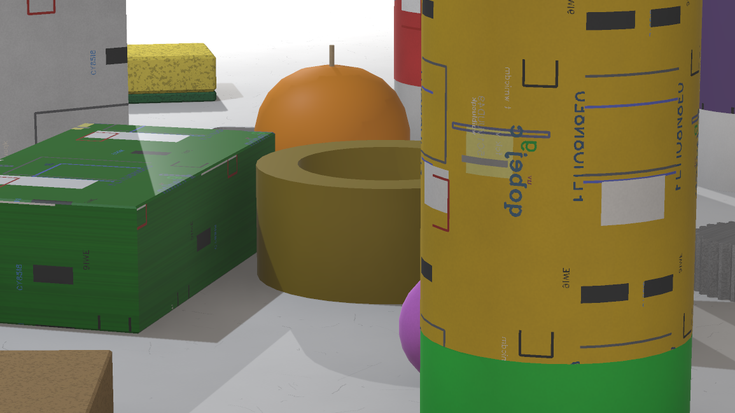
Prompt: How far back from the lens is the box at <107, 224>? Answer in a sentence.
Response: The range from the camera to the box at <107, 224> is 0.879 m.

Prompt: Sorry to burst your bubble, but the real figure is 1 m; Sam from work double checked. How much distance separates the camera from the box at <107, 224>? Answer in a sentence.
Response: The box at <107, 224> has a depth from the camera of 1 m.

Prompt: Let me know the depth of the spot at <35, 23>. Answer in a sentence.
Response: The range from the camera to the spot at <35, 23> is 1.238 m.

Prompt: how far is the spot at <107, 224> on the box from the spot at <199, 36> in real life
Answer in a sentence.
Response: Measured in 3D, the distance from the spot at <107, 224> on the box to the spot at <199, 36> is 0.979 m.

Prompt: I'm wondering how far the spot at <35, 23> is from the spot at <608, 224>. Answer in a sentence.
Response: From the spot at <608, 224> to the spot at <35, 23> it is 0.534 m.

